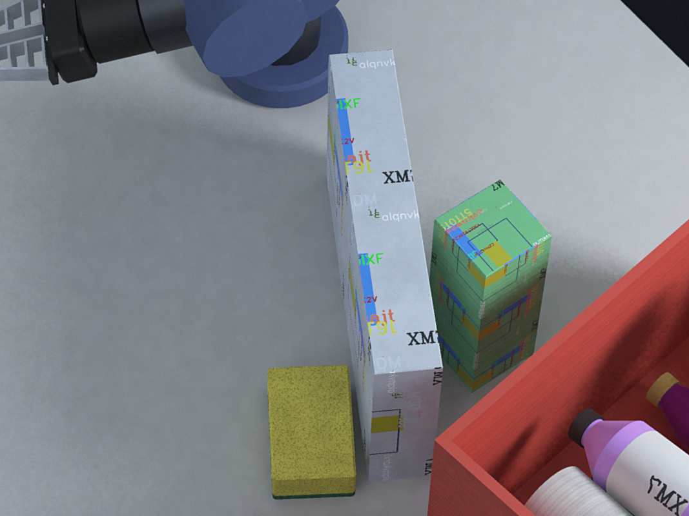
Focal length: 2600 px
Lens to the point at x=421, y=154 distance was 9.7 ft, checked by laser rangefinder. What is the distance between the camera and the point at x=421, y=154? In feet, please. 9.7 ft.
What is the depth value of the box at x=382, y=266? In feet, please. 8.5 ft.
